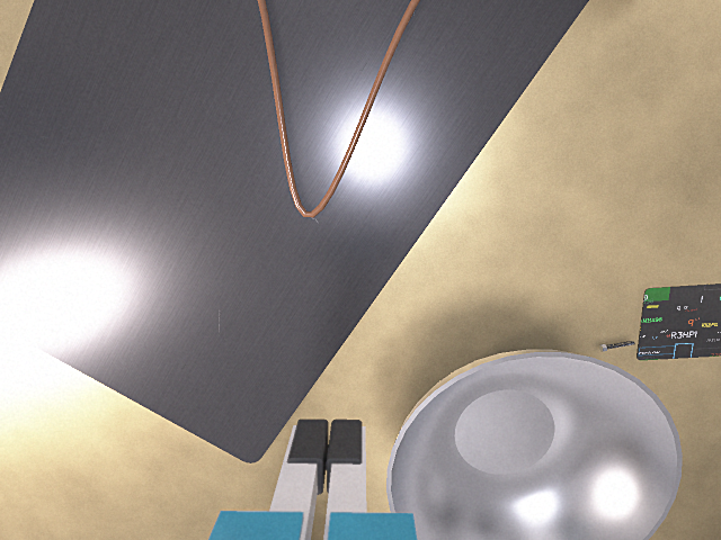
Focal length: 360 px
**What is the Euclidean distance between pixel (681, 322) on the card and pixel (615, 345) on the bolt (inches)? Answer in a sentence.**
My estimate is 1.8 in.

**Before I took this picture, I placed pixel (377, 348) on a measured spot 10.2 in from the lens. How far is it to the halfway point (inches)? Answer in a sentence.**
Going by the figure you gave, it's 5.1 in.

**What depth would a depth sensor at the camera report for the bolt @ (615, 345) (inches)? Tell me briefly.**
9.9 in.

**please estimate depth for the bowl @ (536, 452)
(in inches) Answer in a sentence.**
The camera is 10.7 in from the bowl @ (536, 452).

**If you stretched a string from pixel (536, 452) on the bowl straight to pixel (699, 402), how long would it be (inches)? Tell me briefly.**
Straight line: 4.8 in.

